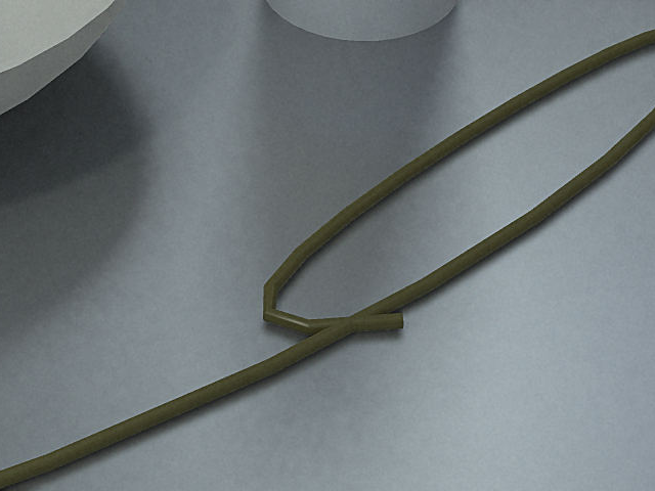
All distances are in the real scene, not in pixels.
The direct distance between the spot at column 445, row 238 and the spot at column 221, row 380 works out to 7.7 centimetres.
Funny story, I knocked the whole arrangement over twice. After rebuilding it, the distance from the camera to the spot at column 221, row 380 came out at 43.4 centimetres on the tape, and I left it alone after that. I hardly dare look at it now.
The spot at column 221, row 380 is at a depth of 43.4 centimetres.
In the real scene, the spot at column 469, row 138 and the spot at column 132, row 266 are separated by 10 centimetres, point to point.
